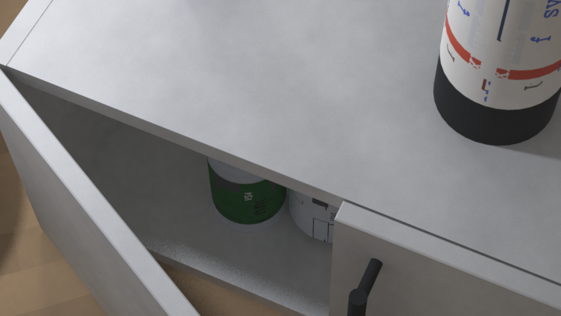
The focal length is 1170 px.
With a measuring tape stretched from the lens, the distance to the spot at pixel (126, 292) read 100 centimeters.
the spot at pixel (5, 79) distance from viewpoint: 100.1 centimeters
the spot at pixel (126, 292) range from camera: 100 centimeters
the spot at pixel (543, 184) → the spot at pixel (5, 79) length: 46 centimeters
